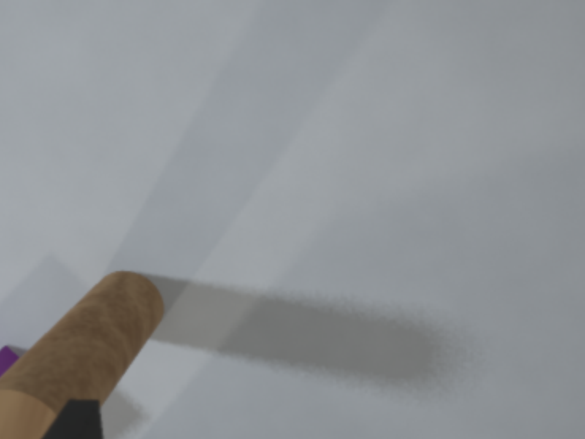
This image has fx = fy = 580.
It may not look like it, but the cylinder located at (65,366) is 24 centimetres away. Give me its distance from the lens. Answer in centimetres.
24

